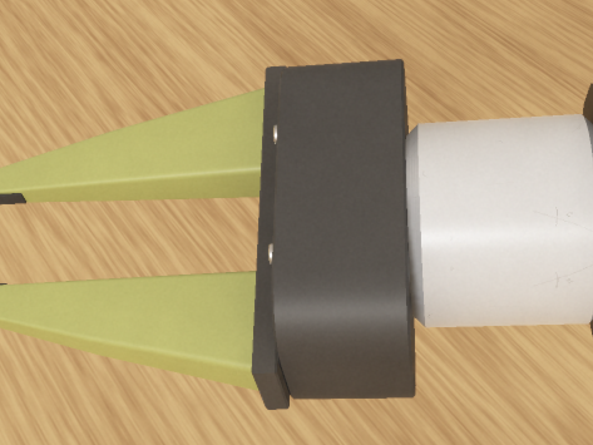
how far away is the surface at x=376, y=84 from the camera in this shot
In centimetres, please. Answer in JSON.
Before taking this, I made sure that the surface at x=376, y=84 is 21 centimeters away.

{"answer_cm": 21}

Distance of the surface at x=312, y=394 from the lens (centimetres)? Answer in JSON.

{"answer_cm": 20.9}

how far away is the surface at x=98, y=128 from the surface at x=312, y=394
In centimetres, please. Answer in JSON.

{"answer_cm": 28.7}

